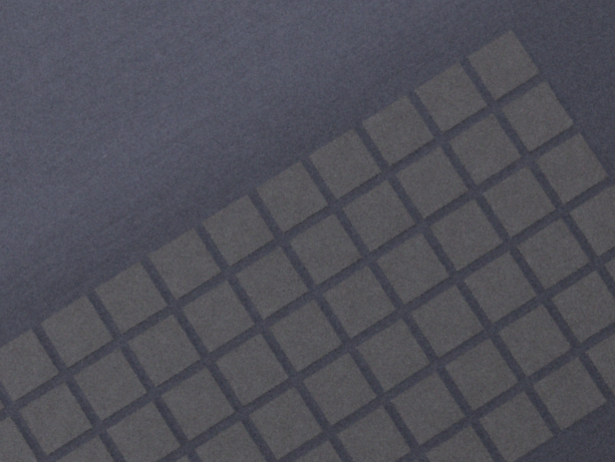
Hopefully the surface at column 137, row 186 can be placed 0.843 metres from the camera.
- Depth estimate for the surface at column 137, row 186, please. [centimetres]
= 79.5
